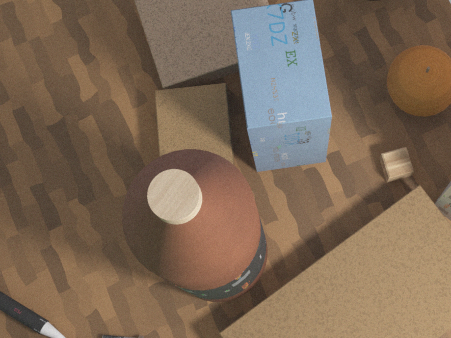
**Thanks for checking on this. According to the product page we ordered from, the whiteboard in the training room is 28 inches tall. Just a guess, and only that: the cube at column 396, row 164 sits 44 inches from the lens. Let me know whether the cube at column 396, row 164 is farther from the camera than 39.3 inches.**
No.

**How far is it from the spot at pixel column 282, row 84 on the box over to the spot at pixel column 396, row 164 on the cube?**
~7.1 inches.

